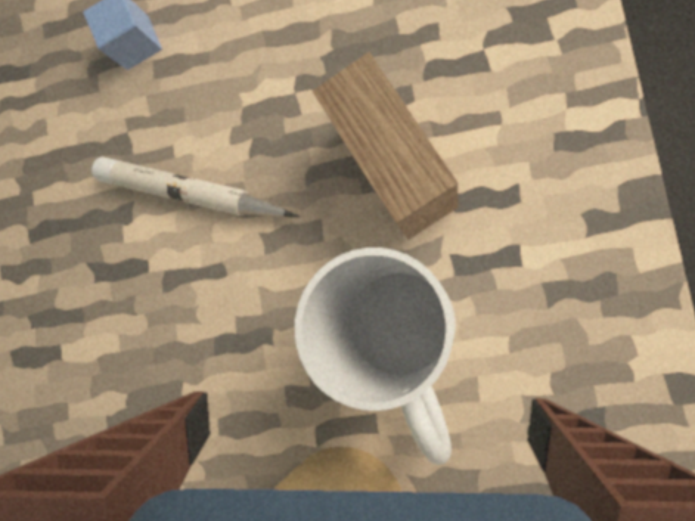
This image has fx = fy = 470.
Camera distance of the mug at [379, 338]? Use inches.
11.1
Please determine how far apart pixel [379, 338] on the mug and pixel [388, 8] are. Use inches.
8.5
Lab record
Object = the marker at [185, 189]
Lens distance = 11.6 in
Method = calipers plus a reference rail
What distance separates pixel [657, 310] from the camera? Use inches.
9.4
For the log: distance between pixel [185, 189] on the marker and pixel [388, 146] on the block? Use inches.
5.4
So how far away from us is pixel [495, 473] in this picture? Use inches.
9.8
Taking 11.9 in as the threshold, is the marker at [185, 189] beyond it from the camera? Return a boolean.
False
